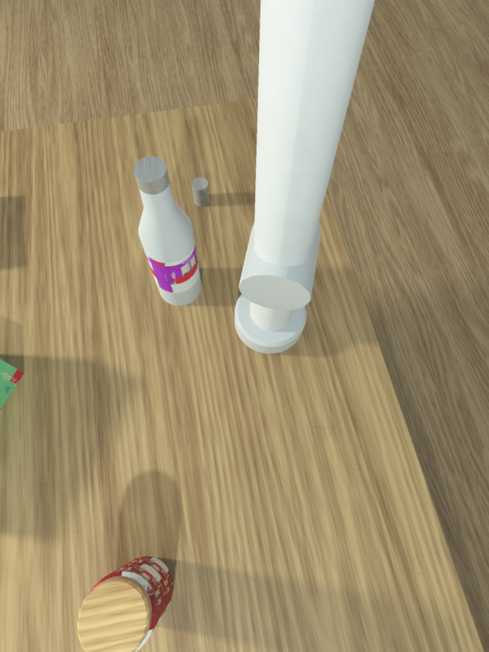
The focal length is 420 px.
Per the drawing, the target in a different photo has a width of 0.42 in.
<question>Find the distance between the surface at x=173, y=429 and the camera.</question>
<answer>21 in</answer>
